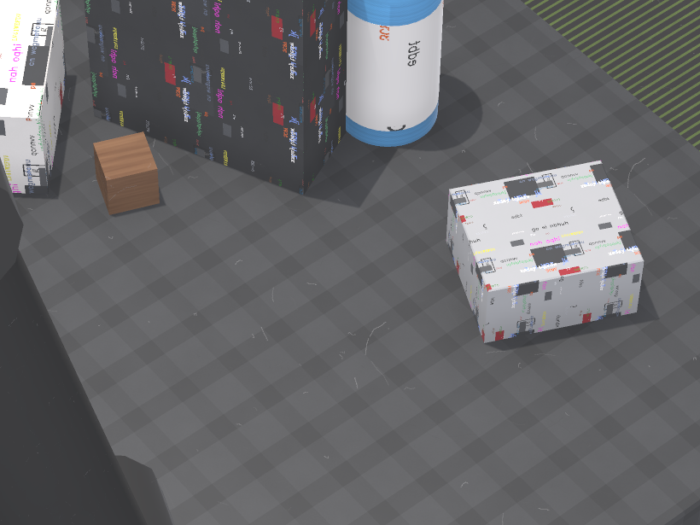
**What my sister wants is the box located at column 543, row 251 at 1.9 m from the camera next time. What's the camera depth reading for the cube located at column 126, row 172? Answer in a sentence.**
It's about 1.77 m away.

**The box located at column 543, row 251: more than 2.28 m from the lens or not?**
no

